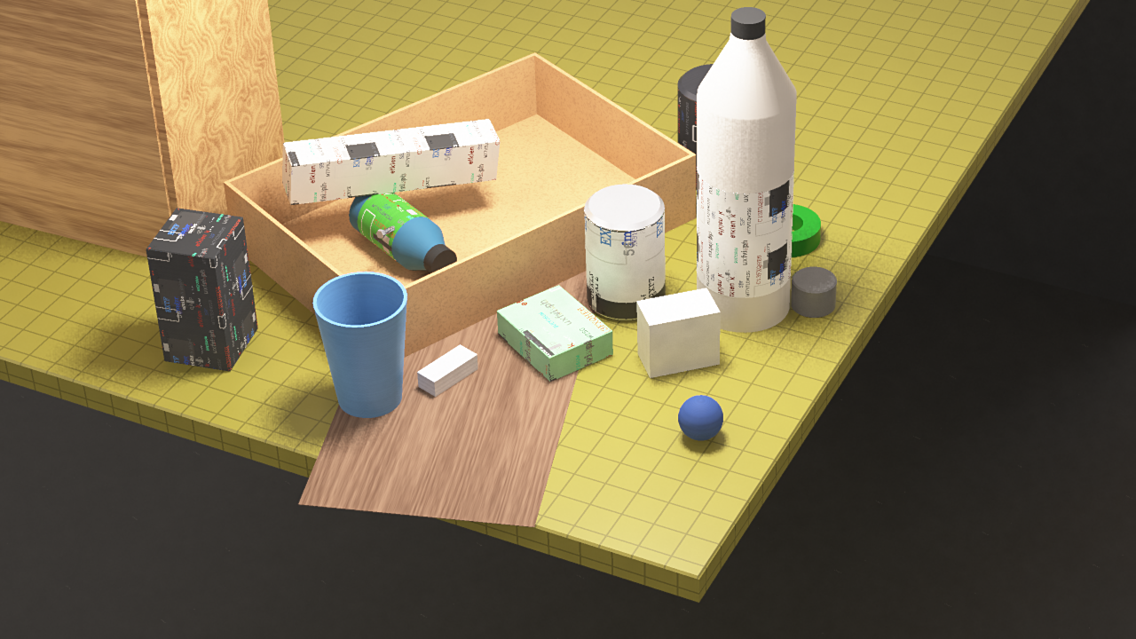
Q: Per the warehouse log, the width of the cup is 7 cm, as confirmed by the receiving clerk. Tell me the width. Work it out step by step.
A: Physical size = 7.0 cm (your figure)
Answer: 7.0 cm
